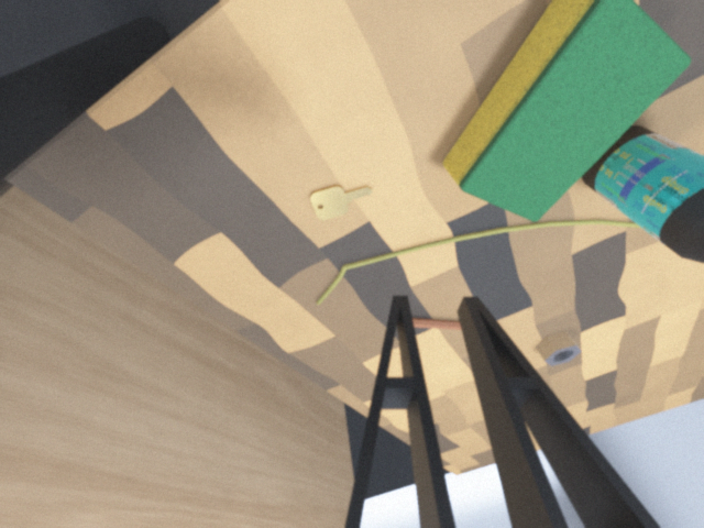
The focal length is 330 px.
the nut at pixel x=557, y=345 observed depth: 0.39 m.
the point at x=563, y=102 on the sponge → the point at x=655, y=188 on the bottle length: 0.08 m.
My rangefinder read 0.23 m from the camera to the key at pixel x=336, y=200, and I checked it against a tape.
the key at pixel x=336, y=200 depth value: 0.23 m.
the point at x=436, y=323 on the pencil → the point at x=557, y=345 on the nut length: 0.17 m.
